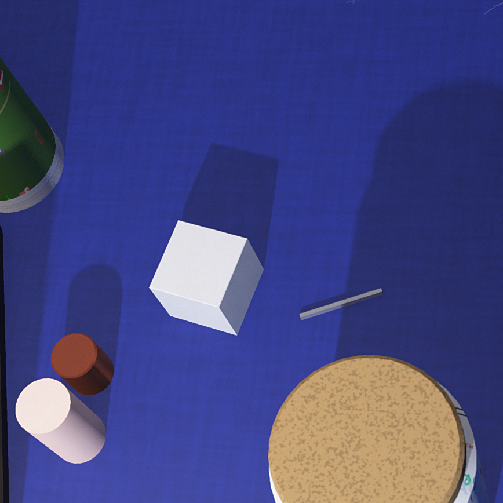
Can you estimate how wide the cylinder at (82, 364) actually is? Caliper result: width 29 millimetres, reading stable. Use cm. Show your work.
True span ~ 2.9 cm (given)
No estimate is needed, so the answer is 2.9 cm.
